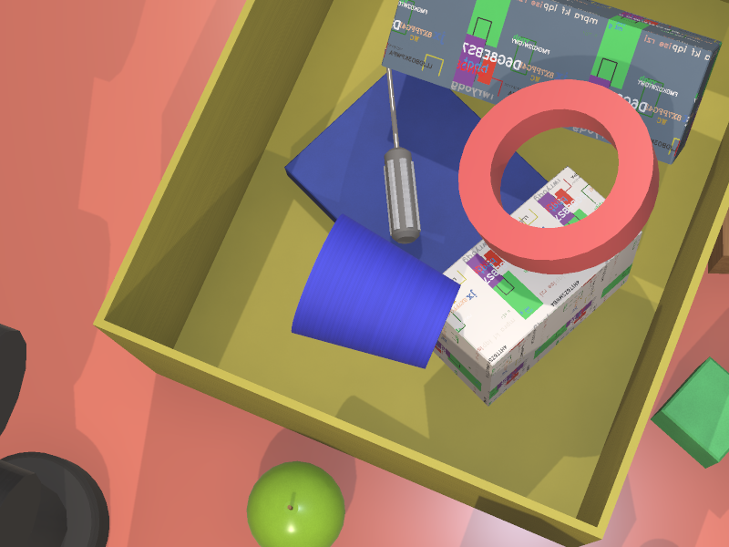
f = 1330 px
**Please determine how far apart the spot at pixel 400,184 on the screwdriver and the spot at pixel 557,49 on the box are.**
Roughly 13.7 cm

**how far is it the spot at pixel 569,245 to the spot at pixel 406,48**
Roughly 18.2 cm

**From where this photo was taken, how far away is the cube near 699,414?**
Roughly 83.2 cm

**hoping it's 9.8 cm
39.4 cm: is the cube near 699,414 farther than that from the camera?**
Yes

